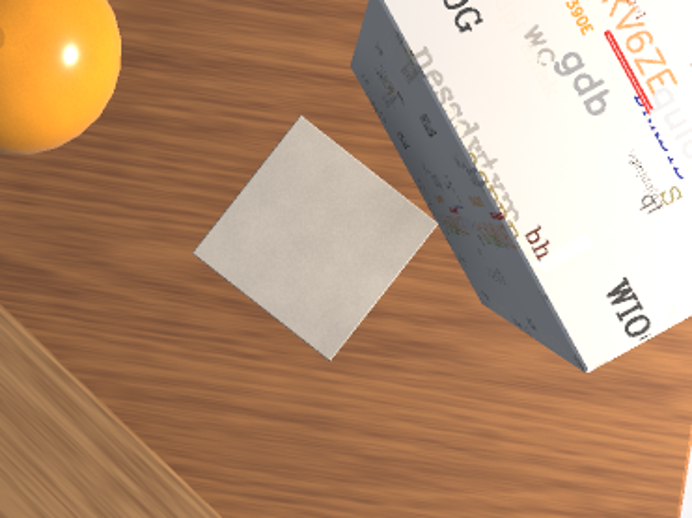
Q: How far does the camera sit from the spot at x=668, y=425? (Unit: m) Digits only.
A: 0.45
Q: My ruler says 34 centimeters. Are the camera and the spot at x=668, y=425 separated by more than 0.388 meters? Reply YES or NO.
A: NO
